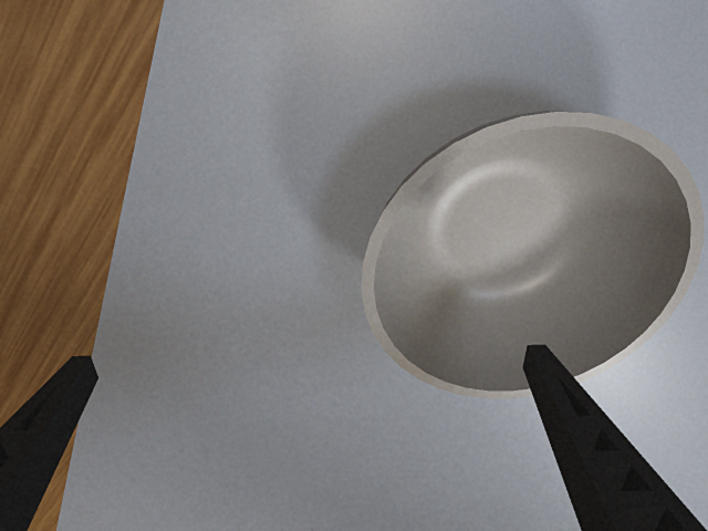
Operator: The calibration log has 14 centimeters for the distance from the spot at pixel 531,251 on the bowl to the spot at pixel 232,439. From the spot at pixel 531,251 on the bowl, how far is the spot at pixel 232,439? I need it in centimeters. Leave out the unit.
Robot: 14
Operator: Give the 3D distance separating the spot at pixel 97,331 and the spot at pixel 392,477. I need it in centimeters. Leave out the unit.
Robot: 13.8
